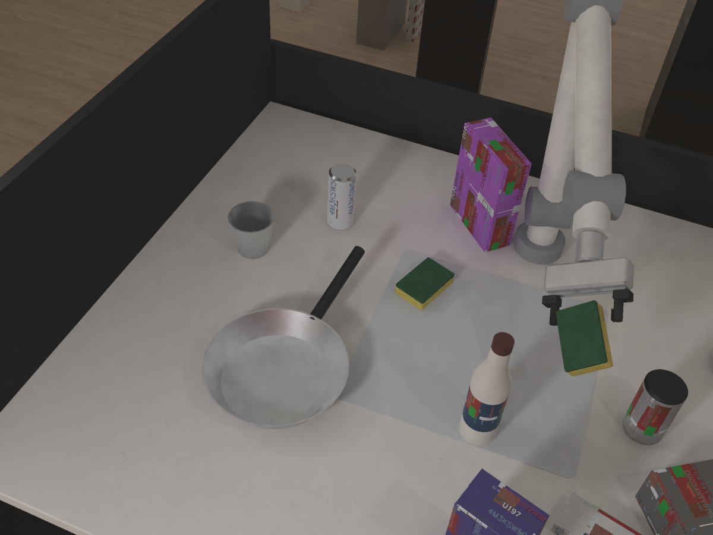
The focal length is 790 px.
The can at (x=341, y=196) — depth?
approx. 151.1 centimeters

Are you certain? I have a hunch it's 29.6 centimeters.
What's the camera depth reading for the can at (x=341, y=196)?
approx. 151.1 centimeters

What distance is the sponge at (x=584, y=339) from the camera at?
approx. 115.8 centimeters

